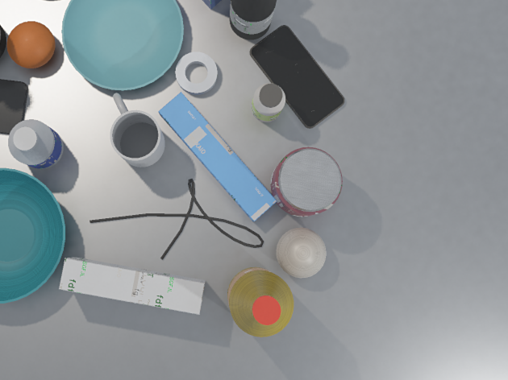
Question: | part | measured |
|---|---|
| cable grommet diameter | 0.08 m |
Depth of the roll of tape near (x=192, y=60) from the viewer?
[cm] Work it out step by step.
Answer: Actual span: about 5.7 cm
Endpoints: (176, 73), (216, 73)
Span in pixels = 216 - 176 = 40 px
Focal length: about 980 px
Distance = focal length * actual span / span in pixels = 980 * 5.7 / 40 = 139.7 cm
